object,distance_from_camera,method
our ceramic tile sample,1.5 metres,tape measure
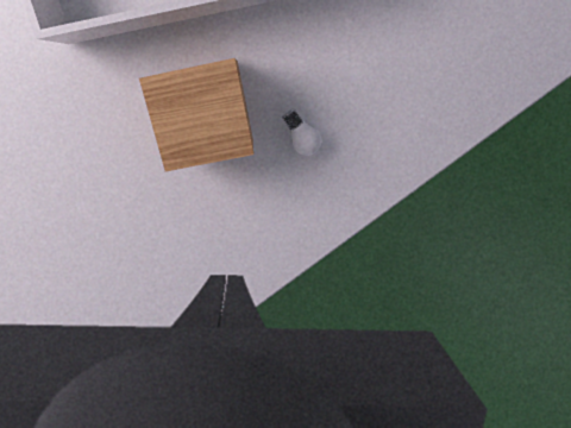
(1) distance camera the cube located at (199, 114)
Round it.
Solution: 0.23 metres
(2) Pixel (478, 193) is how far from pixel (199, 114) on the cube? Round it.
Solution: 1.02 metres
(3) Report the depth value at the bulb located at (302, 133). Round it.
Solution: 0.28 metres
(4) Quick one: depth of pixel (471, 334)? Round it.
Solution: 1.24 metres
